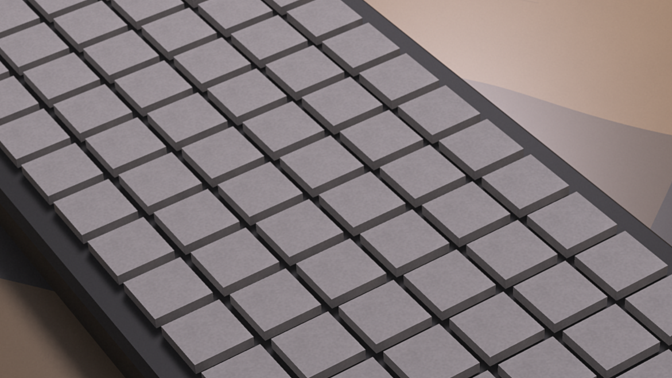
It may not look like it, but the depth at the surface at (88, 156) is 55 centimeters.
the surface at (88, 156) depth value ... 55 centimeters.
